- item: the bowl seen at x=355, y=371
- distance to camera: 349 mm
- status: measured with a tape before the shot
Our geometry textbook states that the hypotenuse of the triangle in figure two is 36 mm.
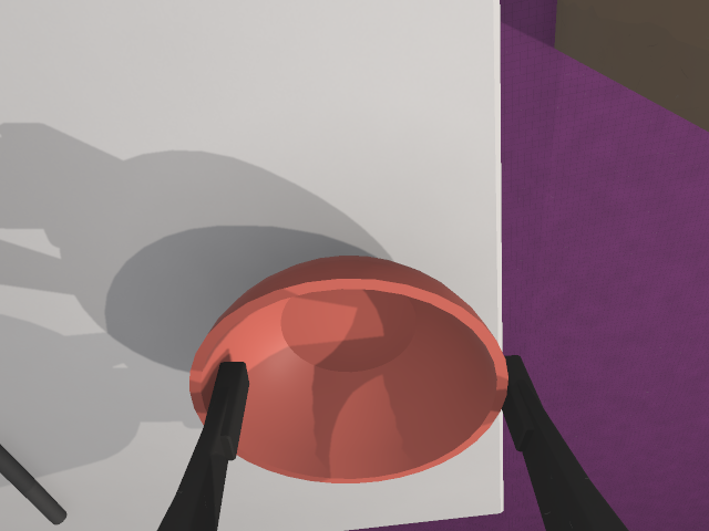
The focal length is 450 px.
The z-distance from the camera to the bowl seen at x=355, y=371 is 349 mm.
